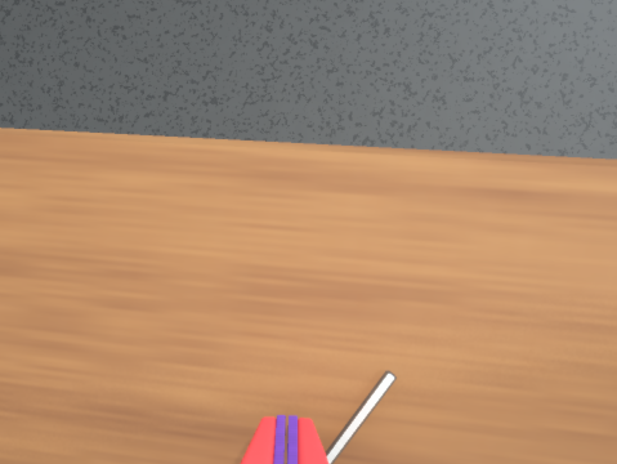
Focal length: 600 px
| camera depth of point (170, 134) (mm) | 802 |
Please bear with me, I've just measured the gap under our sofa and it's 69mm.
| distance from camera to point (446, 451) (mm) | 150 |
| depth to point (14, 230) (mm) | 166 |
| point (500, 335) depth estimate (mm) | 147 |
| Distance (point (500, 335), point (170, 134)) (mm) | 713 |
